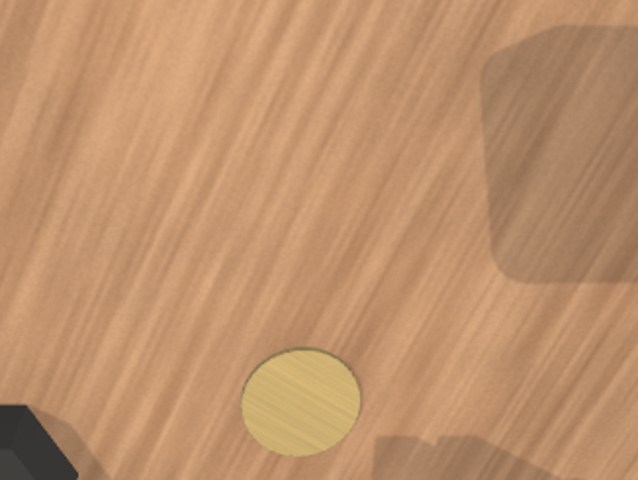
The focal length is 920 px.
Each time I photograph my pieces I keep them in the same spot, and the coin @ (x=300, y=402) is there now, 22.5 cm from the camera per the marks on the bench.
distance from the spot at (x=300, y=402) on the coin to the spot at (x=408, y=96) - 7.8 cm
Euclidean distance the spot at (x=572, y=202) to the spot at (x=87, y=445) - 13.2 cm
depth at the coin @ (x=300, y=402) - 22.5 cm
